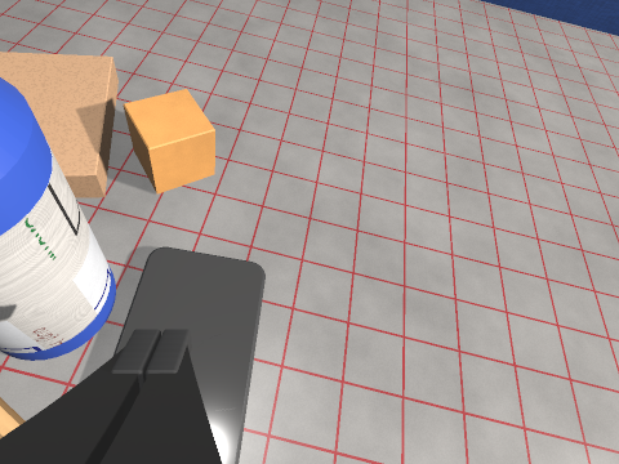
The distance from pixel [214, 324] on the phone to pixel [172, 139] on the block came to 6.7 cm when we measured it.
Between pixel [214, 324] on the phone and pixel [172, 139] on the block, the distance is 6.7 cm.
